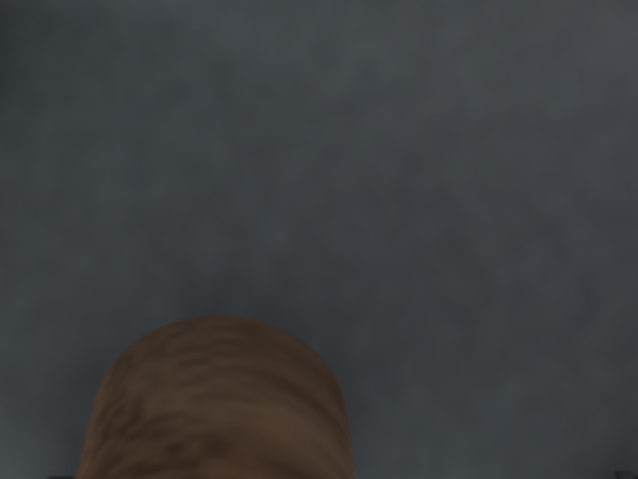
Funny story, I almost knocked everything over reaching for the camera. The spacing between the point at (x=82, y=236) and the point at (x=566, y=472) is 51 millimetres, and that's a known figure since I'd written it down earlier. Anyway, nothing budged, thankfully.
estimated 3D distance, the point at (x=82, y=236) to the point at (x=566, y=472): 51 millimetres.
